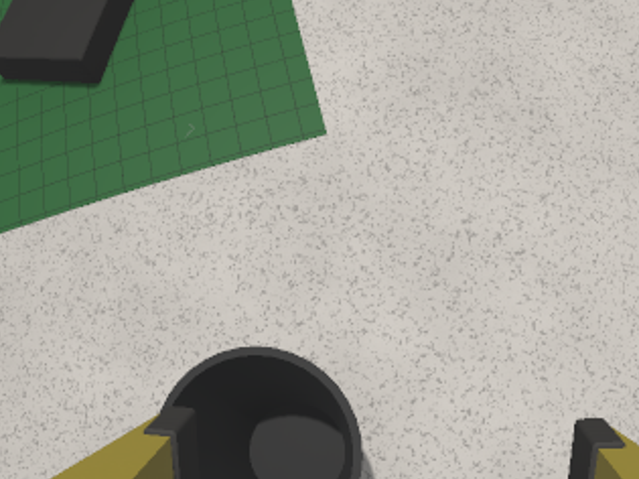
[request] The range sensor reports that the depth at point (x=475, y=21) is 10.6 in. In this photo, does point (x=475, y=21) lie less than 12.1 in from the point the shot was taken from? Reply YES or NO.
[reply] YES
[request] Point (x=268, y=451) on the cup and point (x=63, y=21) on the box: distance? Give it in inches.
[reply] ~8.2 in
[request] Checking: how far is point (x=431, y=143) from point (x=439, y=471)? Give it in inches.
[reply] ~5 in
